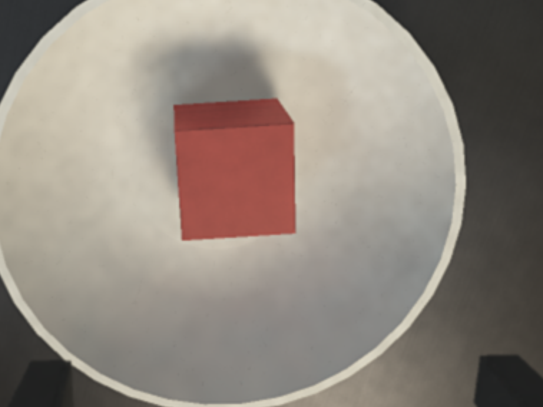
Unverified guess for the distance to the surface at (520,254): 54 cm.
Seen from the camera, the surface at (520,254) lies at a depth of 28.8 cm.
